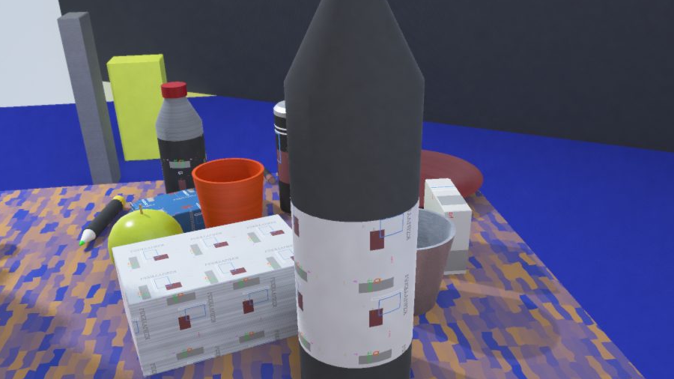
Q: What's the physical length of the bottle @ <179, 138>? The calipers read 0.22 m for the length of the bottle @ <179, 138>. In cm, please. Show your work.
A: Physical size ≈ 22.0 cm (as stated)
Answer: 22.0 cm
